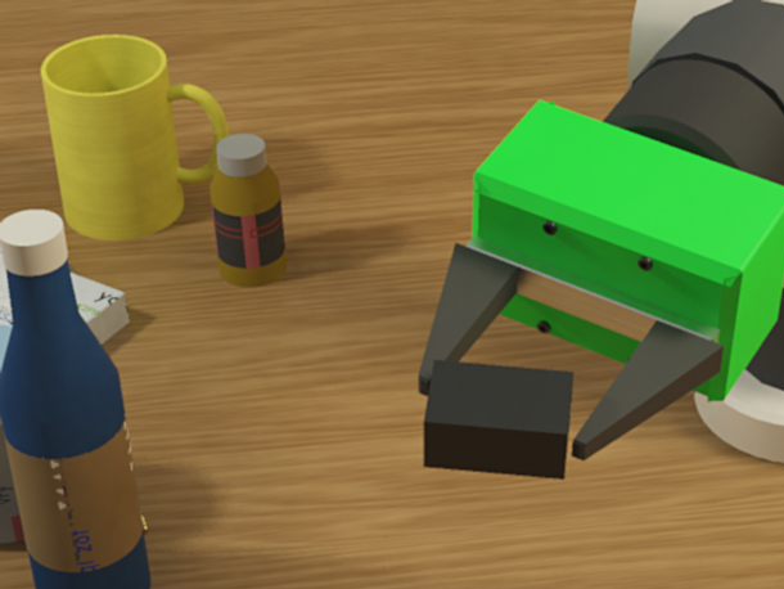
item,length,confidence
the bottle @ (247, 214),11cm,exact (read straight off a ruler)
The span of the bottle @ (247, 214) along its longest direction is 11cm.
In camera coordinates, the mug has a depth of 147cm.
